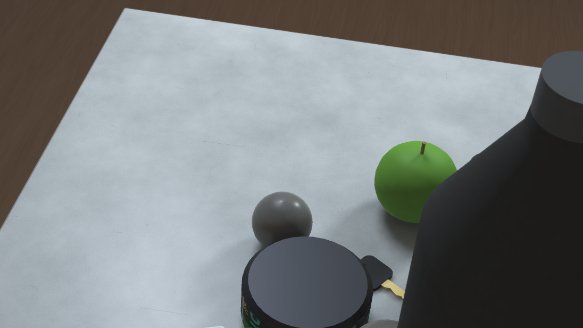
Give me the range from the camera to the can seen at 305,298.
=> ~591 mm
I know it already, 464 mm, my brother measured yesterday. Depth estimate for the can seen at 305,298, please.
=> 464 mm
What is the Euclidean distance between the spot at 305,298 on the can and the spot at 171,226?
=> ~106 mm
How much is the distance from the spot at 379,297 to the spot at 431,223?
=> ~226 mm
